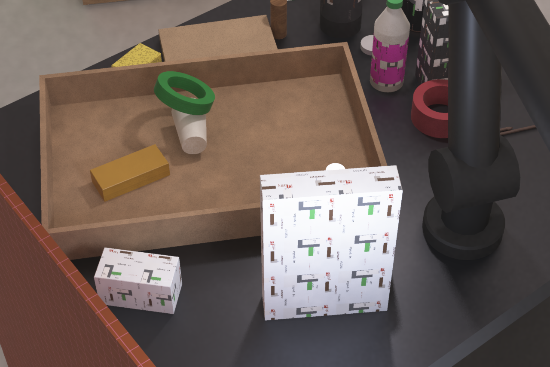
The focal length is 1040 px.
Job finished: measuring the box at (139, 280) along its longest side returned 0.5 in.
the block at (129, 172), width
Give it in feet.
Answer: 0.2 ft.
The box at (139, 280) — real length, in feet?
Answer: I think there's been a mix-up: it looks like 0.5 ft, not 0.5 in.
